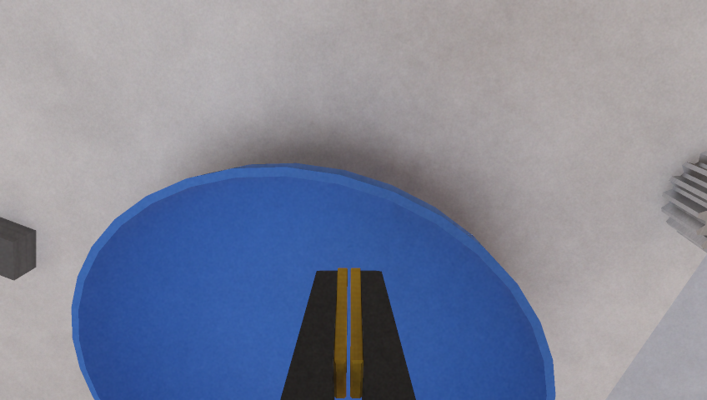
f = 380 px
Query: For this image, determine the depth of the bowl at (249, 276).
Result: 19.9 cm.
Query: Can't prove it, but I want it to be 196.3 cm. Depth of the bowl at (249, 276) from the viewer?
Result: It's 19.9 cm away.
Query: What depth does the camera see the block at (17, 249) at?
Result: Close to 20.4 cm.
